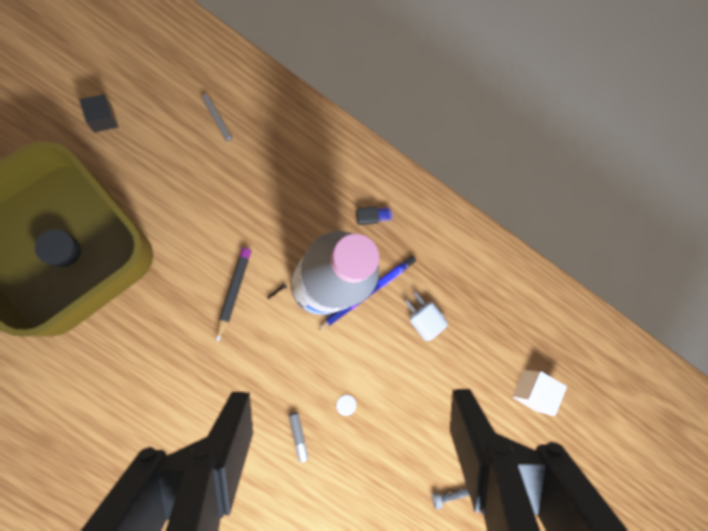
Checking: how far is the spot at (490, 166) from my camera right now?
1.403 m
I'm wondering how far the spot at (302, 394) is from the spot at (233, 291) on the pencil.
0.122 m
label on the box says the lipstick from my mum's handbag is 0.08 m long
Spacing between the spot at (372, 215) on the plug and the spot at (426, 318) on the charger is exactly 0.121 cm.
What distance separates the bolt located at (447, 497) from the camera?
0.465 m
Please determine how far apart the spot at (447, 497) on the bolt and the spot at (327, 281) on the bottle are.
0.279 m
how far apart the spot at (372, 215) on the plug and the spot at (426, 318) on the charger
Roughly 0.121 m. The 0.121 cm figure must have the wrong number or unit.
